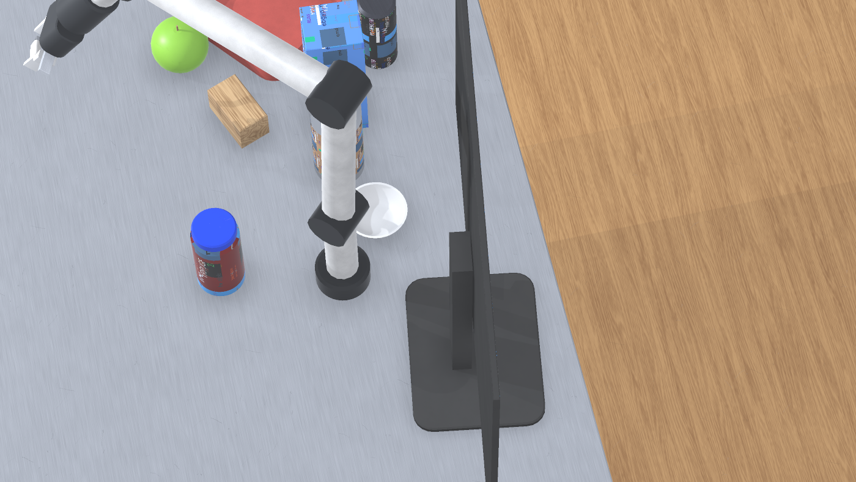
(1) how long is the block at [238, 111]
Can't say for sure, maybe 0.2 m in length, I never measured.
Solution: Approximately 0.09 m.
